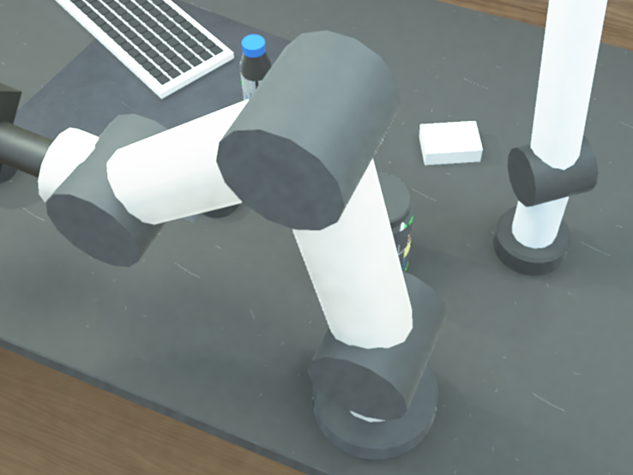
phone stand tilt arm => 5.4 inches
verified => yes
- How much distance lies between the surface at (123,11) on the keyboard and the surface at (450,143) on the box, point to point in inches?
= 22
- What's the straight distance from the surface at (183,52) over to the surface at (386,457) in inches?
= 27
